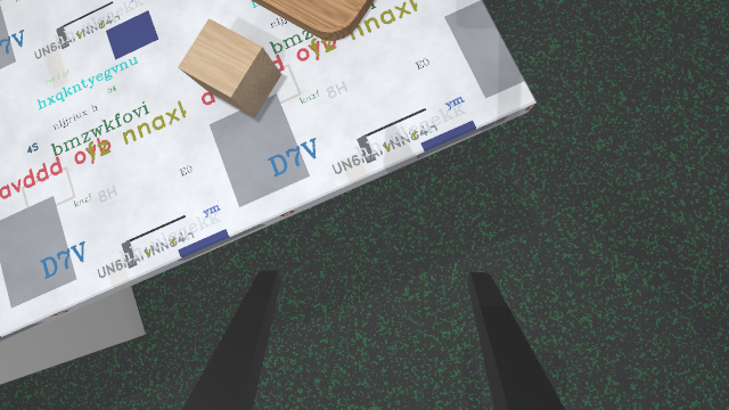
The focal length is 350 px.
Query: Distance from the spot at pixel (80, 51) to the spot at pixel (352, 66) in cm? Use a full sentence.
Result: The spot at pixel (352, 66) and the spot at pixel (80, 51) are 31.7 cm apart.
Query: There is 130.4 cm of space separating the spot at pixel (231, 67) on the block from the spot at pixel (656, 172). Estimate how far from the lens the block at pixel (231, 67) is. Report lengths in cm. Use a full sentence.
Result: The block at pixel (231, 67) is at a depth of 31.7 cm.
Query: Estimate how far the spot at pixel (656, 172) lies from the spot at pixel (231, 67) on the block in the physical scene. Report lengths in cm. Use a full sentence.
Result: Between the spot at pixel (231, 67) on the block and the spot at pixel (656, 172), the distance is 130.4 cm.
